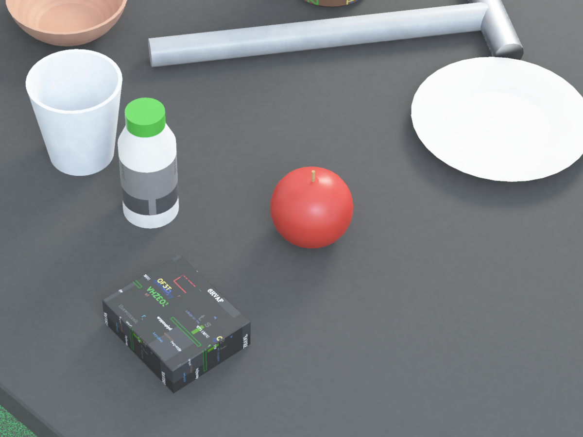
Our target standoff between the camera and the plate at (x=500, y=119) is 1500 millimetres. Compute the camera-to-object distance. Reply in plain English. The plate at (x=500, y=119) sits 1288 millimetres from the camera.
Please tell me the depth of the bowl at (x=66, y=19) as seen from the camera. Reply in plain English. The bowl at (x=66, y=19) sits 1364 millimetres from the camera.
